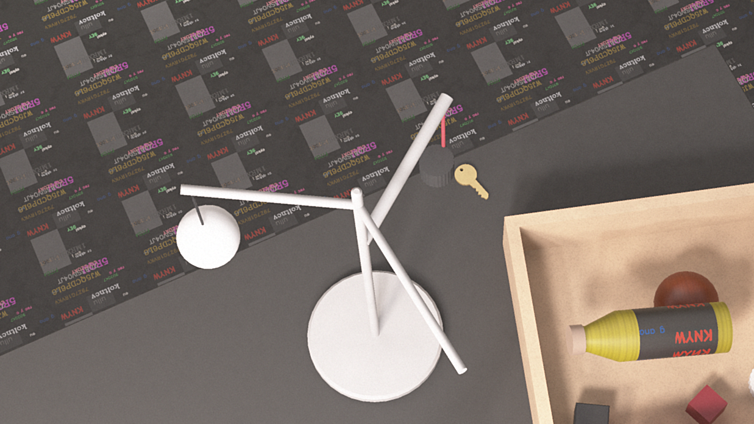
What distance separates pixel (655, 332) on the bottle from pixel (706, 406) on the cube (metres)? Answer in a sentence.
From pixel (655, 332) on the bottle to pixel (706, 406) on the cube it is 0.11 m.
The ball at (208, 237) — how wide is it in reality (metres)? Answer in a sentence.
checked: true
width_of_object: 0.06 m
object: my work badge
The ball at (208, 237) has a width of 0.06 m.
